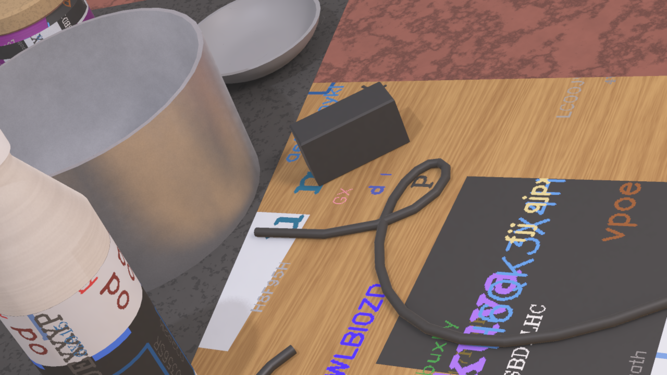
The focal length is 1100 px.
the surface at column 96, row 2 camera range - 291 cm
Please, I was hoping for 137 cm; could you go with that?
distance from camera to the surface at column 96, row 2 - 291 cm
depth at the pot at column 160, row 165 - 59 cm
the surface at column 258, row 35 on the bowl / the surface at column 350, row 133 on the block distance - 20 cm
